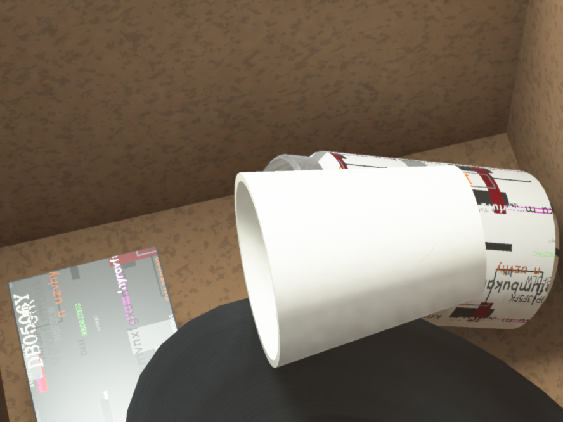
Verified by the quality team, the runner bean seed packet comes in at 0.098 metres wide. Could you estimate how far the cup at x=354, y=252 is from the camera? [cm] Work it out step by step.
Real size: about 6.0 cm
Edges: (348, 169), (378, 331)
Size in the image = sqrt((378 - 348)^2 + (331 - 169)^2) = 165 px
Focal length: about 1550 px
Depth = focal length * real size / size in the image = 1550 * 6.0 / 165 = 56.4 cm
